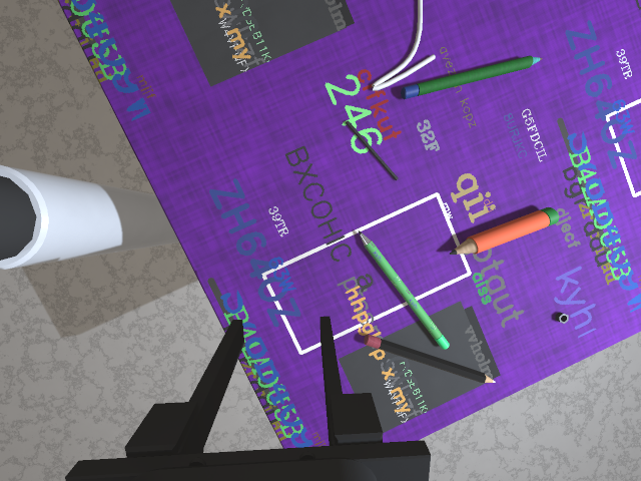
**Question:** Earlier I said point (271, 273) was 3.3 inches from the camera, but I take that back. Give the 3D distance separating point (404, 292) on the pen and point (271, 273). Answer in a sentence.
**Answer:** Taking depth into account, point (404, 292) on the pen and point (271, 273) are 5.1 inches apart.

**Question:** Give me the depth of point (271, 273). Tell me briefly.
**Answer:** Point (271, 273) is at a depth of 10.4 inches.

